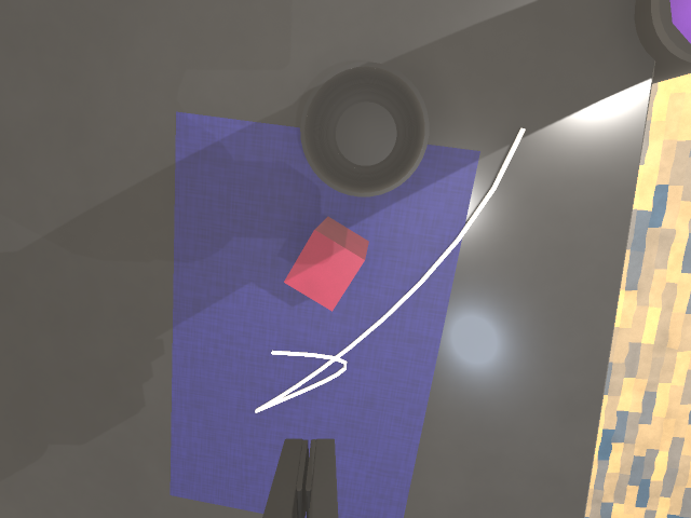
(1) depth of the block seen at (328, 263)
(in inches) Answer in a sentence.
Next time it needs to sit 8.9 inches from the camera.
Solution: The camera sees the block seen at (328, 263) at a depth of 11 inches.
